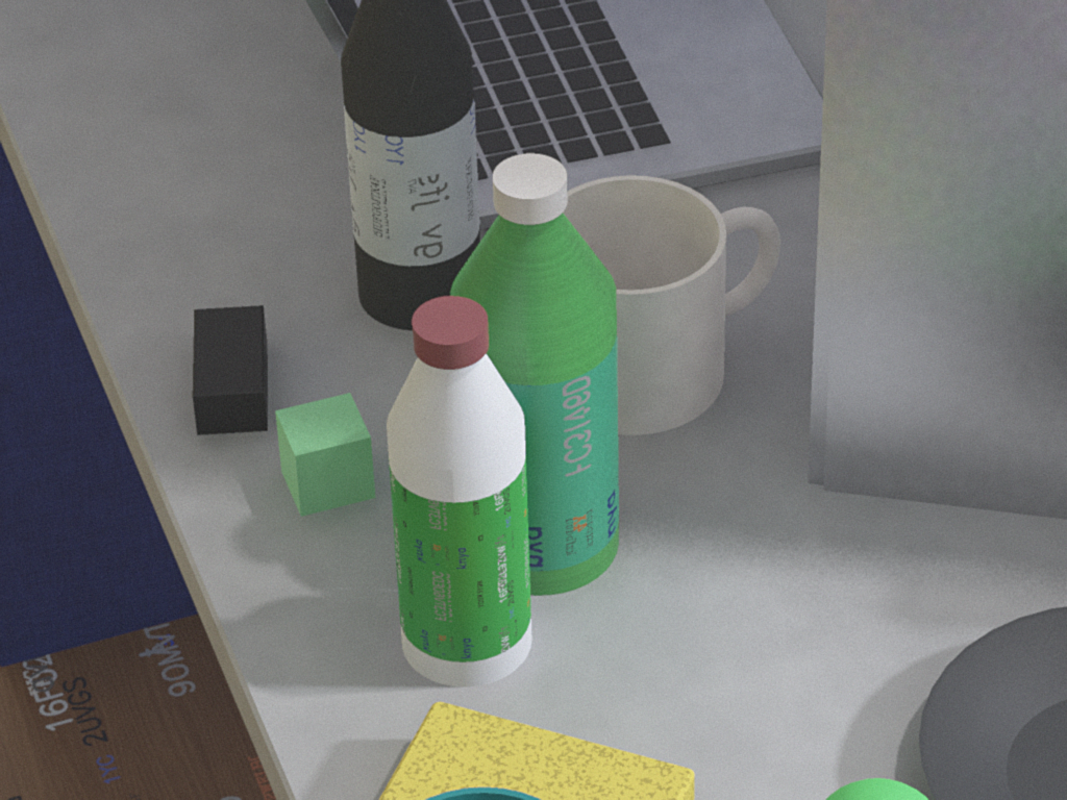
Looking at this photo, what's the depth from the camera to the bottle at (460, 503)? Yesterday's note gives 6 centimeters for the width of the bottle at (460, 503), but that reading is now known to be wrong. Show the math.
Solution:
Actual size ≈ 5.6 cm
Edges: (390, 495), (527, 487)
Apparent size = √((527 - 390)² + (495 - 487)²) = 137 px
Focal length ≈ 3390 px
Distance from the camera = focal length × actual size / apparent size = 3390 × 5.6 / 137 = 138.6 cm
